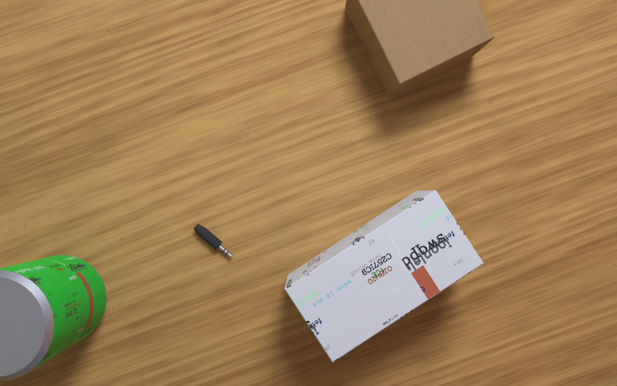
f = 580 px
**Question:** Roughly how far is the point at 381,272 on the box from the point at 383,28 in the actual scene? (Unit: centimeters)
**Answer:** 18.2 centimeters

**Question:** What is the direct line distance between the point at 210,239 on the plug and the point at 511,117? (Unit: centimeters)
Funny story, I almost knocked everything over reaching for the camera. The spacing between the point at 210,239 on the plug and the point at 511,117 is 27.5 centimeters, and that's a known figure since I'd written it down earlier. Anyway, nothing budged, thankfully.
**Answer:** 27.5 centimeters

